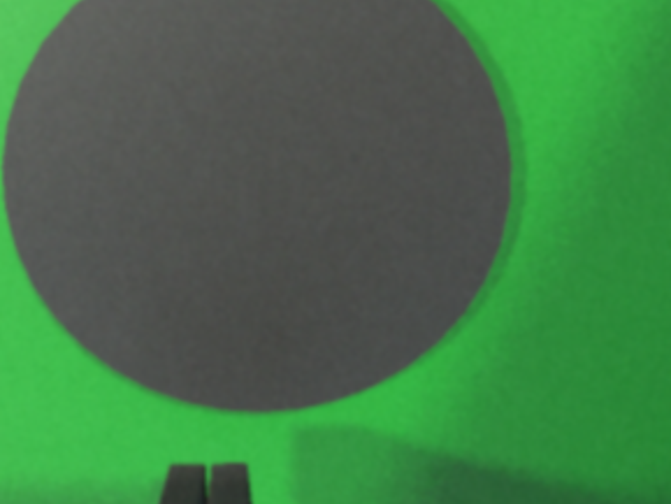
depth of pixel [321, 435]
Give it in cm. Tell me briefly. Somewhere near 16.9 cm.
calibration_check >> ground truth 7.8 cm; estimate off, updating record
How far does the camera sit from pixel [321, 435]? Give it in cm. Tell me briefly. According to the information above, 7.8 cm.
